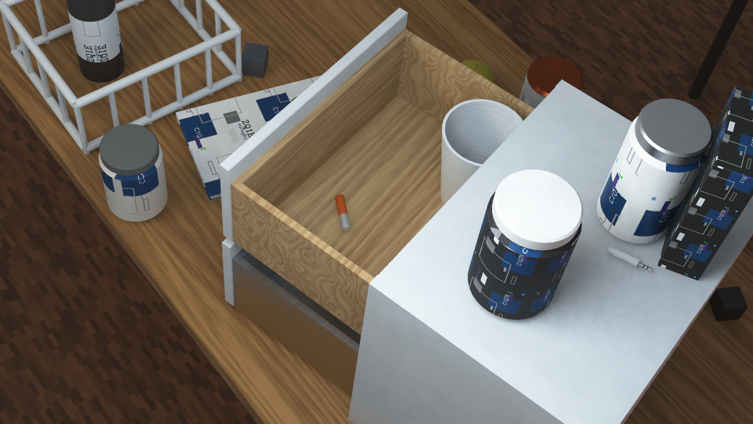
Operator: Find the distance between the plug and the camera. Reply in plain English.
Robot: The z-distance from the camera to the plug is 99cm.
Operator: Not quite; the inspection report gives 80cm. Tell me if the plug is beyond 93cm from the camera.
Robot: No
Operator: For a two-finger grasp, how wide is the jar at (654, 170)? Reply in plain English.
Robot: In reality, the jar at (654, 170) is 5cm wide.
